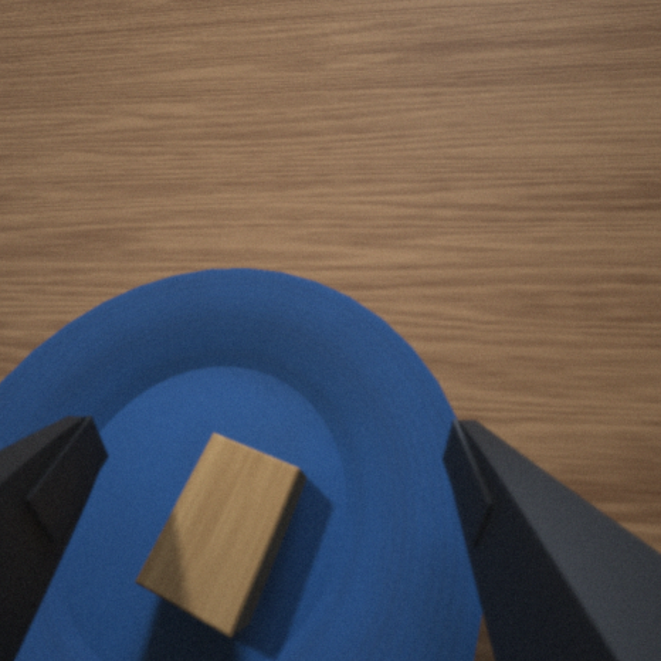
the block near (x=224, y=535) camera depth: 3.3 inches
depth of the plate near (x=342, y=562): 3.6 inches
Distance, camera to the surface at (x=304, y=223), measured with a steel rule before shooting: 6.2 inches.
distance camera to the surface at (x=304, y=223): 6.2 inches
